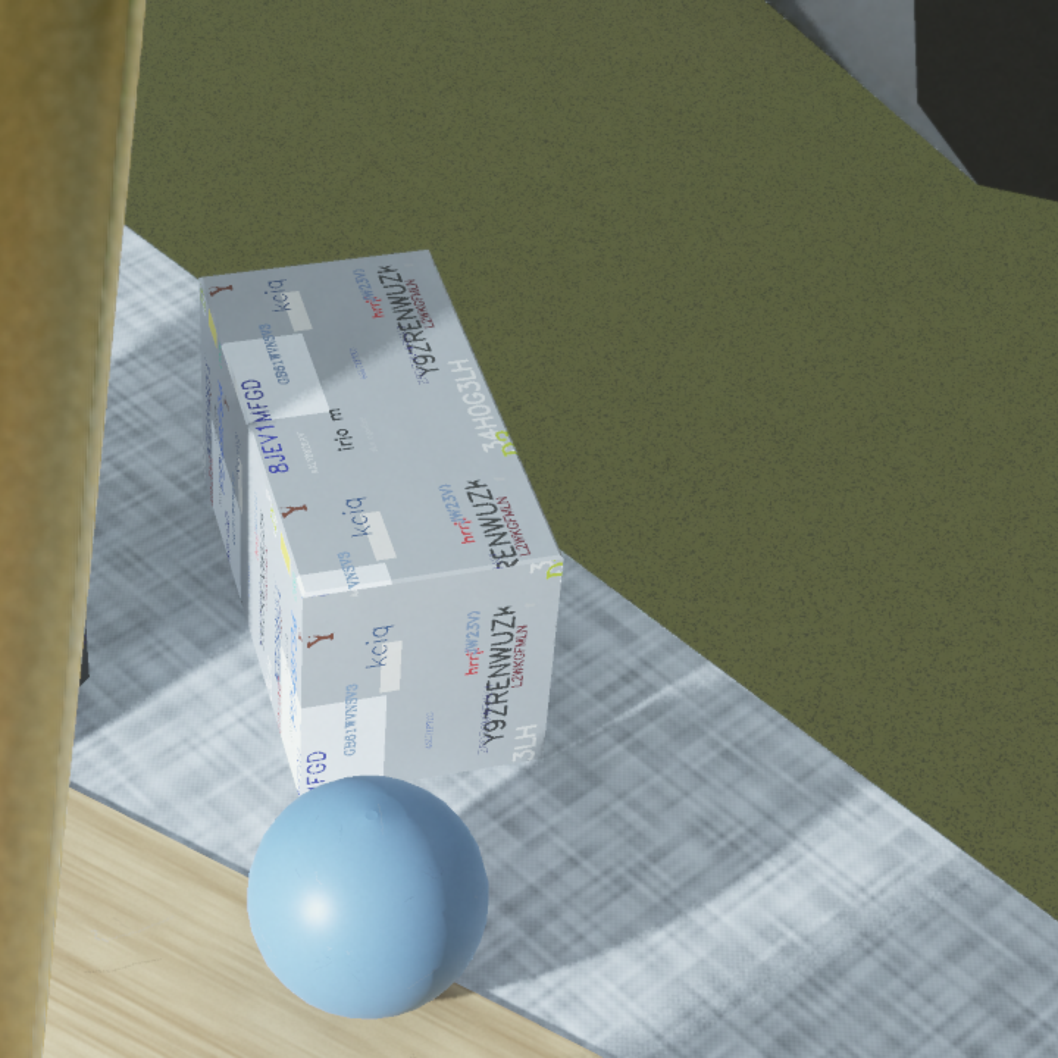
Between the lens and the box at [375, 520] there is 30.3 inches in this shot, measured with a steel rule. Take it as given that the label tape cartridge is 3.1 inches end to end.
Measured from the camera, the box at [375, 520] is 30.3 inches away.
